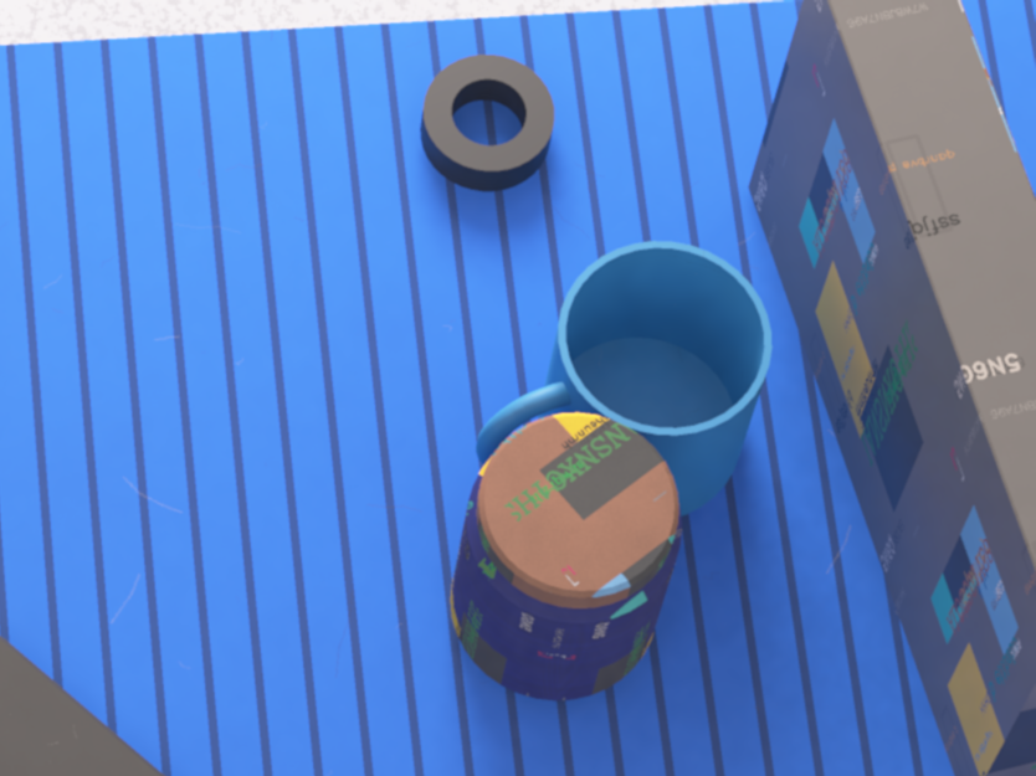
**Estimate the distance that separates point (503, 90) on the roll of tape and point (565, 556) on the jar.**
Roughly 0.27 m

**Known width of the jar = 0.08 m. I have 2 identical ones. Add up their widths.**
0.16 m

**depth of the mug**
Roughly 1.81 m

